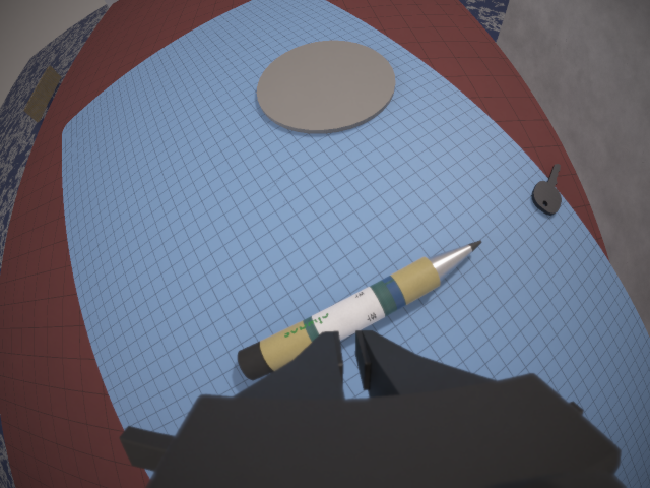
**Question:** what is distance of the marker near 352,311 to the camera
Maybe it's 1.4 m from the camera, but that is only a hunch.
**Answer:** 0.135 m.

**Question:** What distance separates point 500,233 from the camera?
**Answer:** 0.155 m.

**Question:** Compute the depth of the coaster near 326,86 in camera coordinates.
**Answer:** 0.197 m.

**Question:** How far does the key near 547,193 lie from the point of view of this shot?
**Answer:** 0.155 m.

